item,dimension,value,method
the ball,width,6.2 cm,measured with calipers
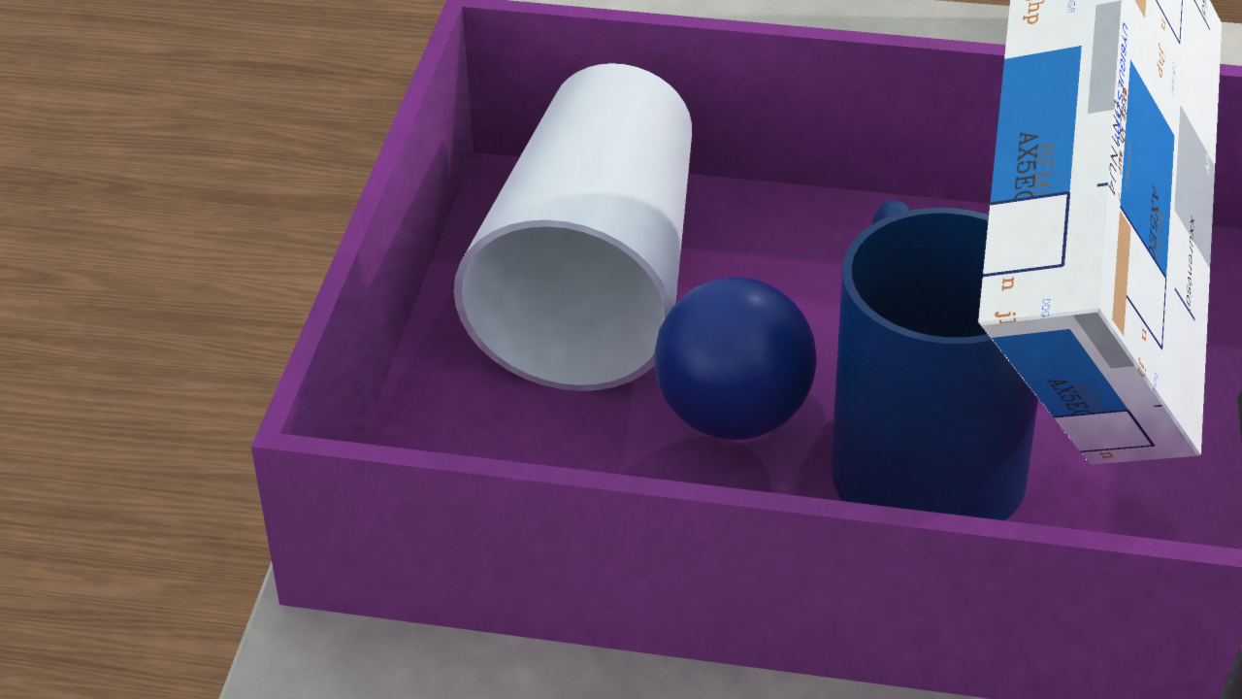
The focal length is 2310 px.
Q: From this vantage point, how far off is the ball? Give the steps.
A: Actual size ≈ 6.2 cm (from the question)
Endpoints: (678, 415), (792, 301)
Apparent size = √((792 − 678)² + (415 − 301)²) = 161 px
Depth = focal length × actual size / apparent size = 2310 × 6.2 / 161 = 89.0 cm
